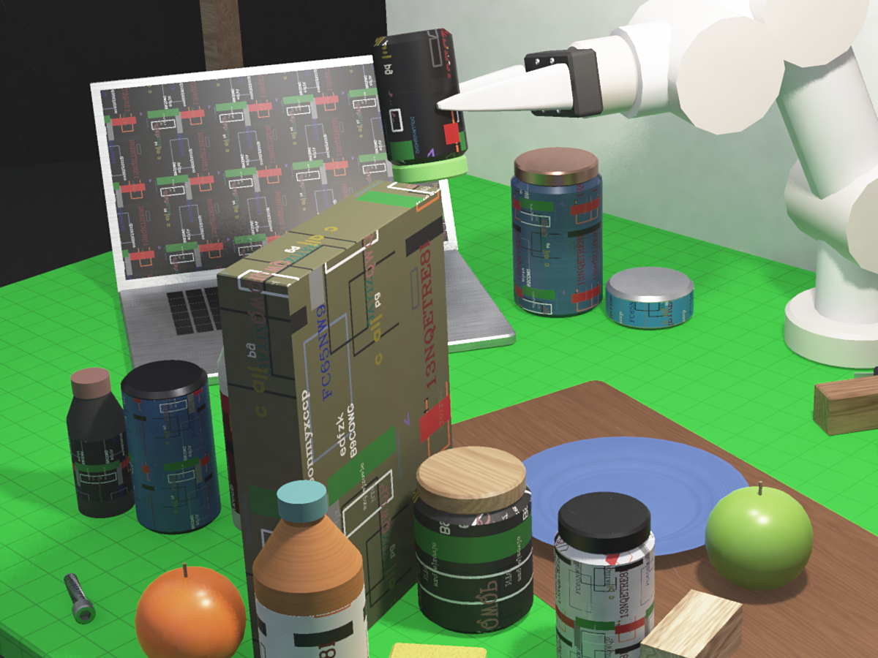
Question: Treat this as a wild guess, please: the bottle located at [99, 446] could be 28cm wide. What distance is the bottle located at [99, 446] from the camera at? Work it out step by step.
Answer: True span ≈ 4.4 cm
Endpoints: (70, 446), (126, 439)
Apparent span = √((126 - 70)² + (446 - 439)²) = 56 px
Focal length ≈ 1780 px
Depth = focal length × true span / apparent span = 1780 × 4.4 / 56 = 139.9 cm
